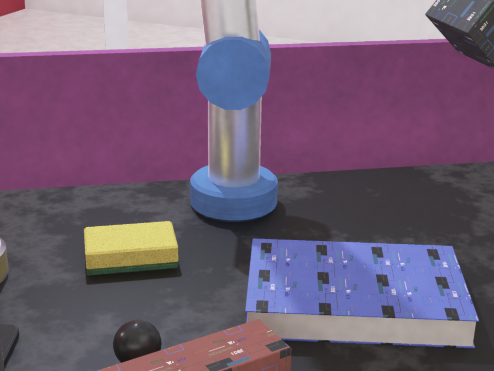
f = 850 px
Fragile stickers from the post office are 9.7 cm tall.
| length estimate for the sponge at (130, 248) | 9.1 cm |
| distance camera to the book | 76.3 cm |
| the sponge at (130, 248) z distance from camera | 84.1 cm |
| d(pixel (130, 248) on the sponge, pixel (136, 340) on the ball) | 17.3 cm |
